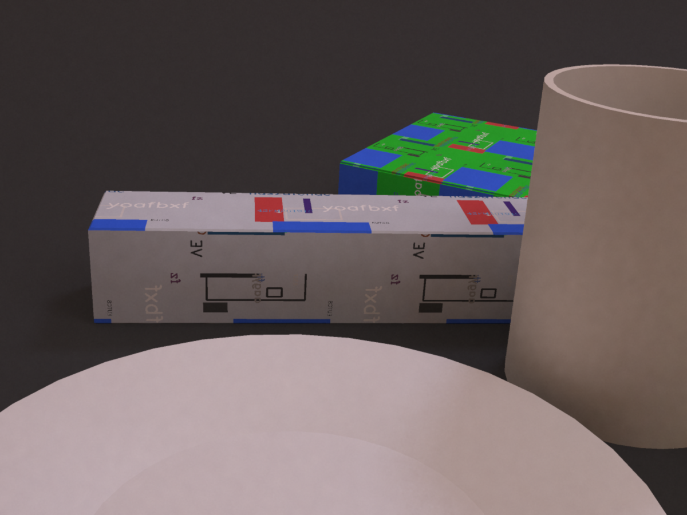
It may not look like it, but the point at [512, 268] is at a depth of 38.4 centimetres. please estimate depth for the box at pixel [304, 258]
roughly 37.3 centimetres
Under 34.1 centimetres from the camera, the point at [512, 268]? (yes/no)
no
